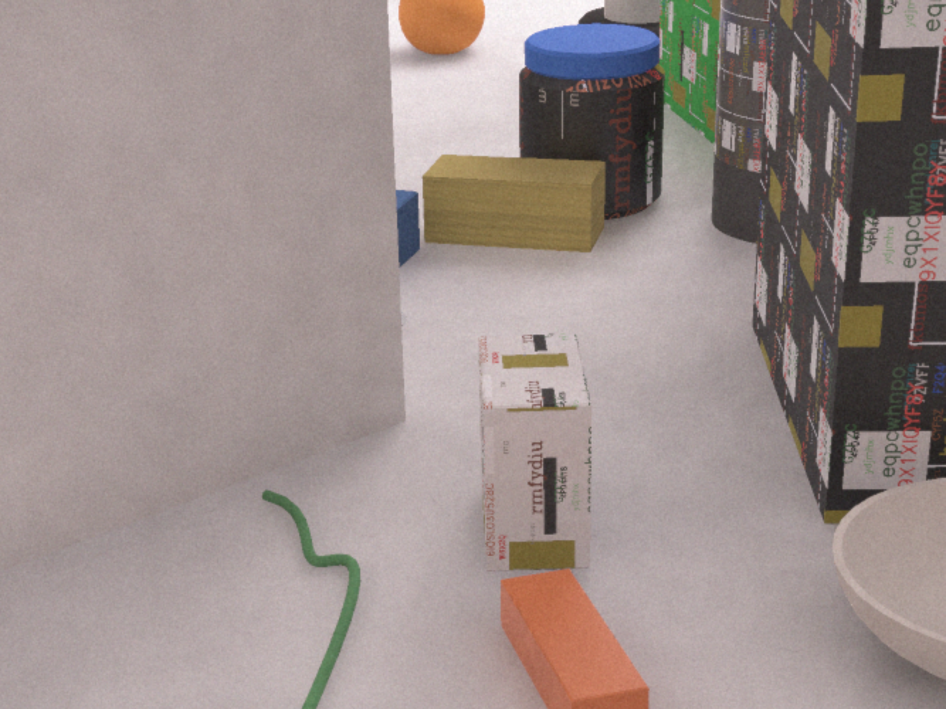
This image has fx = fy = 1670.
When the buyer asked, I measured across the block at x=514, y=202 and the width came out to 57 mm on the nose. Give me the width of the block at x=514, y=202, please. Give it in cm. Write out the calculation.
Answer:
Actual span ≈ 5.7 cm (from the question)
No estimate is needed, so the answer is 5.7 cm.
